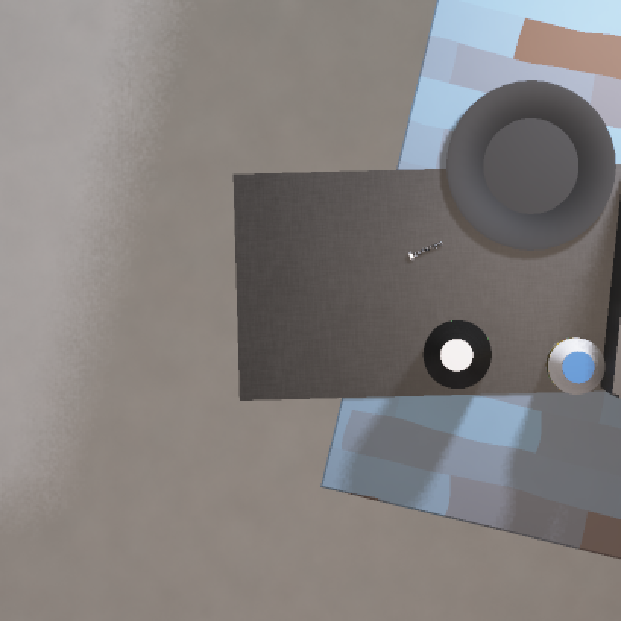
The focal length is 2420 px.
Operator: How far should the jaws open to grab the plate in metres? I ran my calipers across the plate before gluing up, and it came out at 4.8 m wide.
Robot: 4.8 m can't be right. It looks like about 0.17 m.
